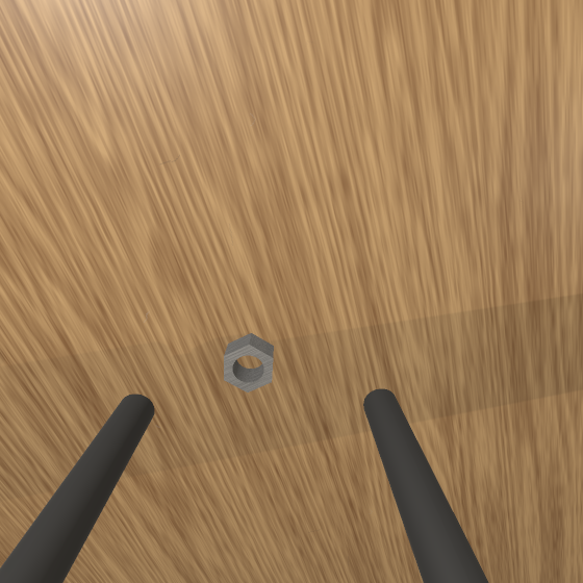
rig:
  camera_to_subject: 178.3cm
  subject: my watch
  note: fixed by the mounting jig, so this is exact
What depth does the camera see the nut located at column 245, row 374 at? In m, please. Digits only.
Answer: 0.179
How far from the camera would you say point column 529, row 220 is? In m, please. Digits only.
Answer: 0.162
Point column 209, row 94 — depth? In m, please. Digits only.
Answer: 0.139
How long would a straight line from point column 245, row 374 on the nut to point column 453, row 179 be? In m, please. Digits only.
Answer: 0.147
